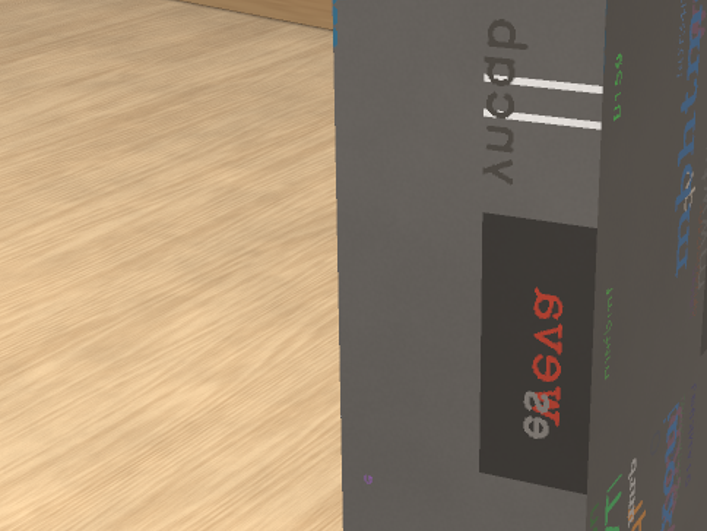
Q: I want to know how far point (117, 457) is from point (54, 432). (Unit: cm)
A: About 3.7 centimetres apart.
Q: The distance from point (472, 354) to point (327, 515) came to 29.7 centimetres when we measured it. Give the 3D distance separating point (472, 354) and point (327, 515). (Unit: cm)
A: From what you told me, 29.7 centimetres.
